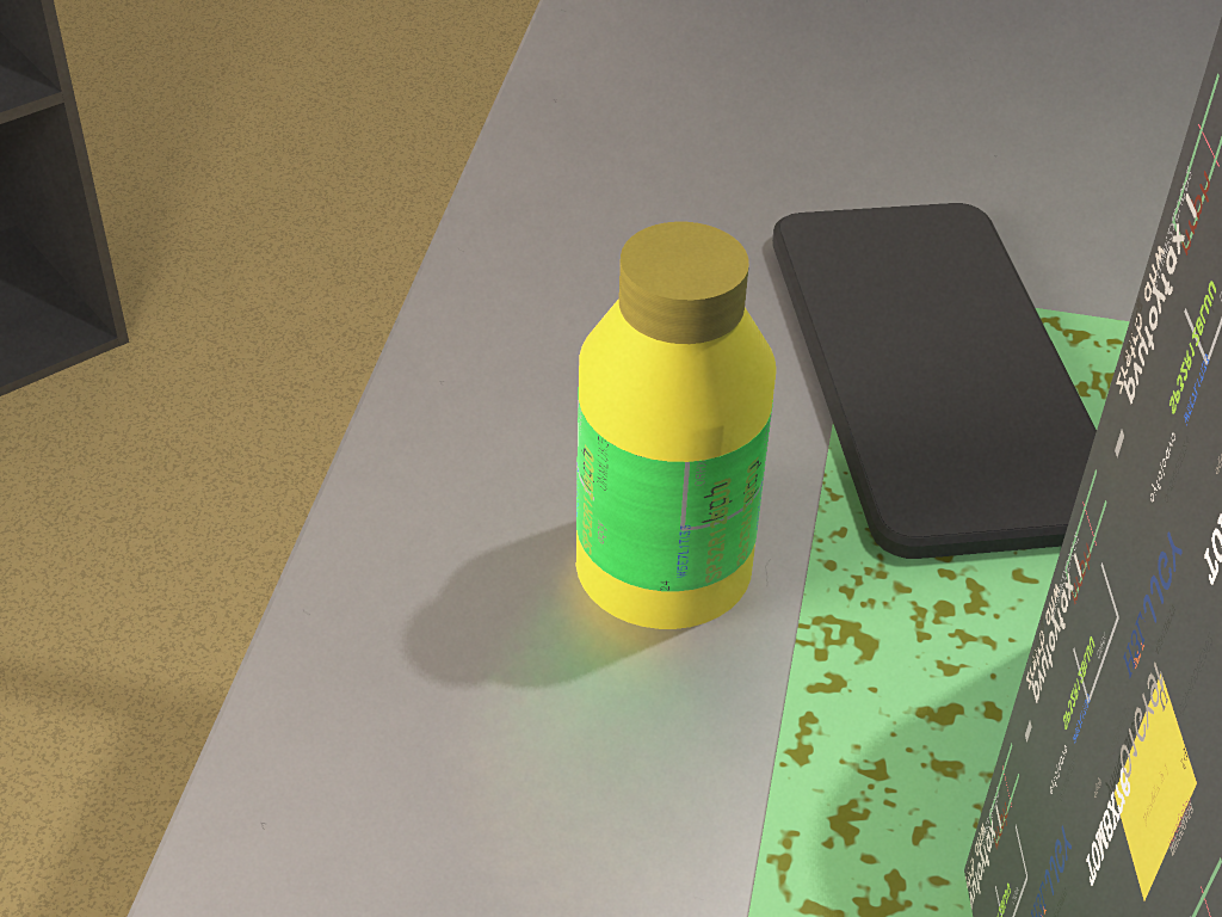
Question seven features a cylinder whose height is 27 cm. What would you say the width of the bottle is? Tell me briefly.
Width-wise, the bottle comes in at 4.7 cm.
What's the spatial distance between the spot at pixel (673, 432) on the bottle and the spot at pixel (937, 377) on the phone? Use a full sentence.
The segment joining the spot at pixel (673, 432) on the bottle and the spot at pixel (937, 377) on the phone has a length of 14 cm.
